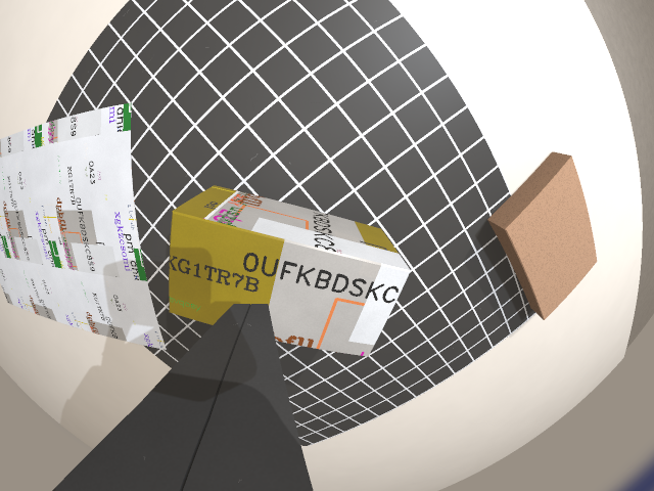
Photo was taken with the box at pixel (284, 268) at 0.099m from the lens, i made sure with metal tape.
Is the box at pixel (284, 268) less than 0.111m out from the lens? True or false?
true
